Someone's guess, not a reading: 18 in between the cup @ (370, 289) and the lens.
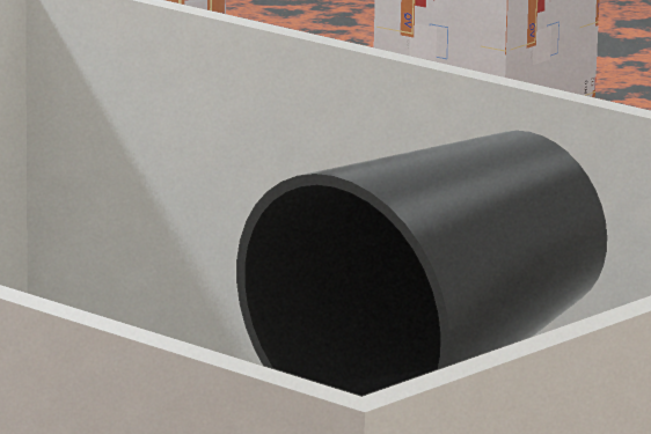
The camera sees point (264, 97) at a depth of 45.2 in.
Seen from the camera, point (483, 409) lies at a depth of 32.5 in.
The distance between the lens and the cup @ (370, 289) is 38.7 in.
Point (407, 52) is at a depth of 61.8 in.
